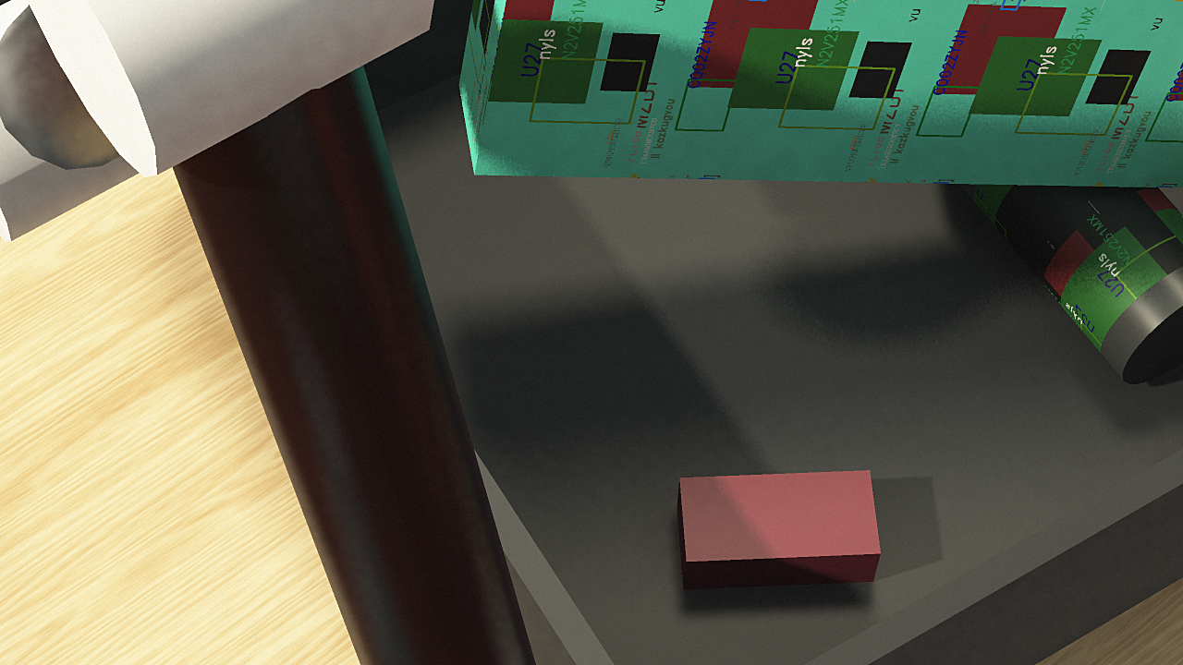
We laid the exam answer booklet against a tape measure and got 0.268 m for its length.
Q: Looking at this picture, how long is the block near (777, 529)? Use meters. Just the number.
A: 0.082
